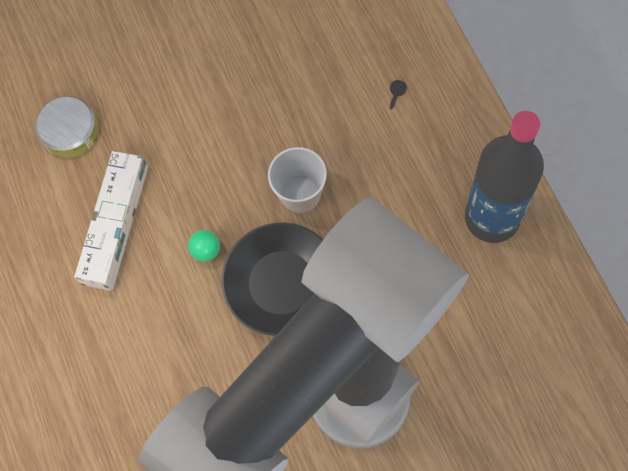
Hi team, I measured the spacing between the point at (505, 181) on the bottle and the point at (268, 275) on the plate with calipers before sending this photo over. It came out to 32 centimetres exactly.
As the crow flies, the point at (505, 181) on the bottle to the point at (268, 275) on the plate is 32 centimetres.
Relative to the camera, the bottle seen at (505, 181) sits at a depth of 103 centimetres.
